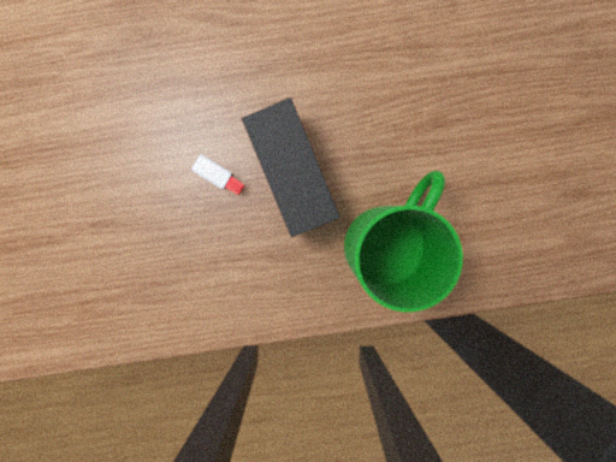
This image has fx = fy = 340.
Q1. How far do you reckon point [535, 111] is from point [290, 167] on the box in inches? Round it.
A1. 10 inches

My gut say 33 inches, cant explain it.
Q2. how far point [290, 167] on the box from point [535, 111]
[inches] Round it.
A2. 10 inches

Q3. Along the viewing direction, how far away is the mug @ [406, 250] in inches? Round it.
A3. 13 inches

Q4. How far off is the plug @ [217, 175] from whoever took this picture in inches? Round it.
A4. 13 inches

